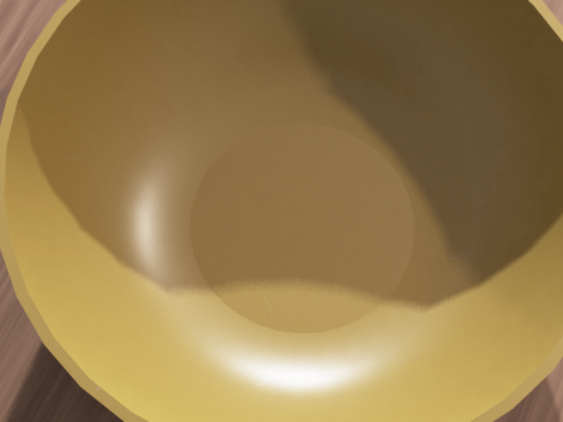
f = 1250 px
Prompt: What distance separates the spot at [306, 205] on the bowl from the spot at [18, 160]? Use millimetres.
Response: 90 mm

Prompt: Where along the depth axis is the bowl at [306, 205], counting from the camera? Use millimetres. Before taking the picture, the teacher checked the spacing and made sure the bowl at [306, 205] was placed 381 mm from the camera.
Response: 381 mm

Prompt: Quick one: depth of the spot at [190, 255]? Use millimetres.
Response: 375 mm

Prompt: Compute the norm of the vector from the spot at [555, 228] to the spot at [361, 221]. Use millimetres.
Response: 60 mm

